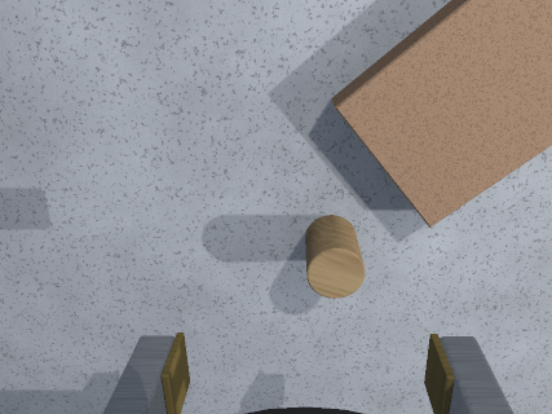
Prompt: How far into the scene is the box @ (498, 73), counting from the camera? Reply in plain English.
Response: 7.9 inches or so.

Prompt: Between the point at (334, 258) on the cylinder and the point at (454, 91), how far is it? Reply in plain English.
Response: 3.5 inches or so.

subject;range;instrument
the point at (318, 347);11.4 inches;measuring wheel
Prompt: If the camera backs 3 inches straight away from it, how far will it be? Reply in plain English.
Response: That would be 14.4 inches.

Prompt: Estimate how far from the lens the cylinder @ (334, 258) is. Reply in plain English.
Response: 8.7 inches from the camera.

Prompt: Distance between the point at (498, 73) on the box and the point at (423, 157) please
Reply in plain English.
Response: It comes to 1.8 inches.

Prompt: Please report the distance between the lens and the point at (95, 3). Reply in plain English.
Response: Depth: 8.6 inches.

